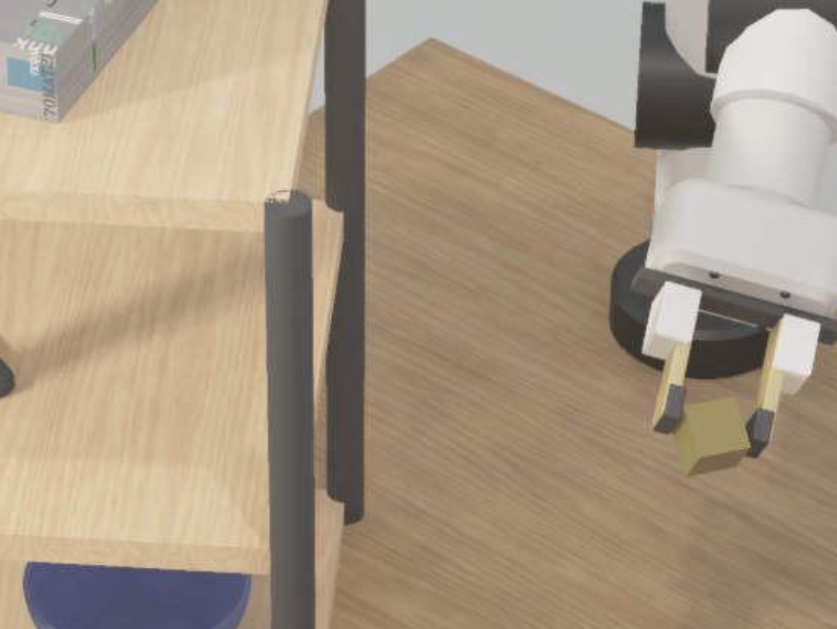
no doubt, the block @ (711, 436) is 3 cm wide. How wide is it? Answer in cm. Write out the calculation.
Physical size = 3.0 cm (your figure)
No estimate is needed, so the answer is 3.0 cm.
